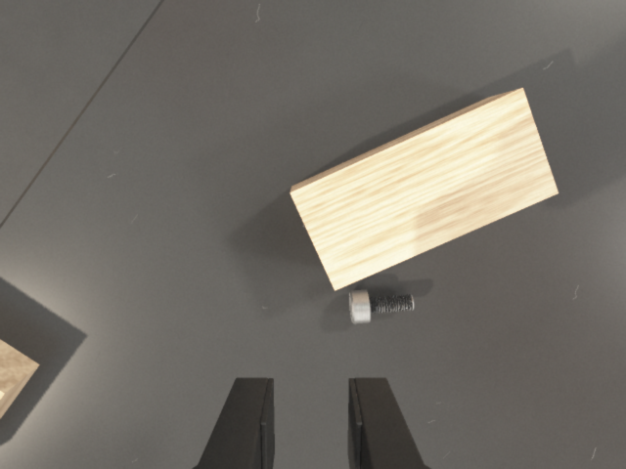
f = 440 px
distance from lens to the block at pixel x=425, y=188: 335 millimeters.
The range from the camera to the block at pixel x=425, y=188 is 335 millimeters.
